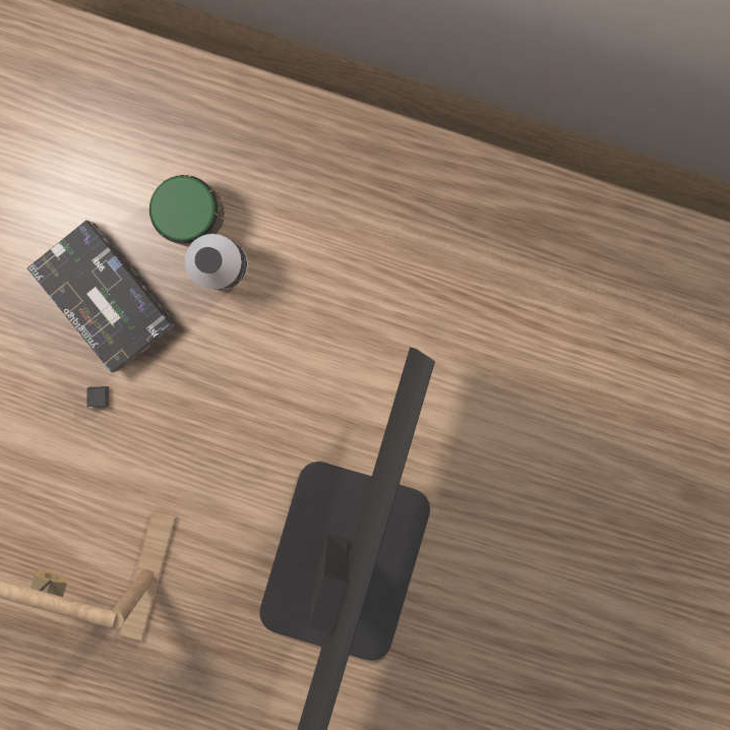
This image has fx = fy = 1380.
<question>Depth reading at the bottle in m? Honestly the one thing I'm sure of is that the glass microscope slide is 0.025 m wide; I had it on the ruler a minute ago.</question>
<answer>1.56 m</answer>
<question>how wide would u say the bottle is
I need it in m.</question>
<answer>0.07 m</answer>
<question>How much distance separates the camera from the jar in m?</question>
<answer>1.63 m</answer>
